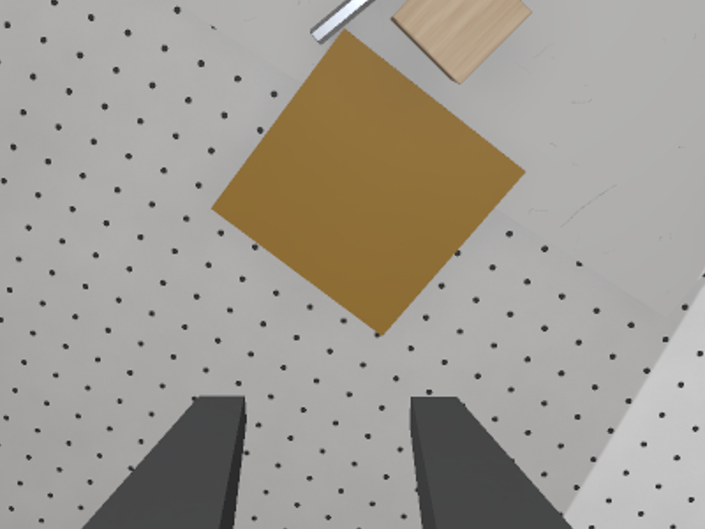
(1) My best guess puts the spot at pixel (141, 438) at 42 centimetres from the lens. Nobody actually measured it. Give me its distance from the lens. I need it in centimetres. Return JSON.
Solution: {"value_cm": 35.9}
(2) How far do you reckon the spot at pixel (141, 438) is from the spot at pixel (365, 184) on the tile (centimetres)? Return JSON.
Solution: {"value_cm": 18}
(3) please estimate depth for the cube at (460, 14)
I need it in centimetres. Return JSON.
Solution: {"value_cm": 24.9}
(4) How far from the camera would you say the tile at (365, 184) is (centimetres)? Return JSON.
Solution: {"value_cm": 30.6}
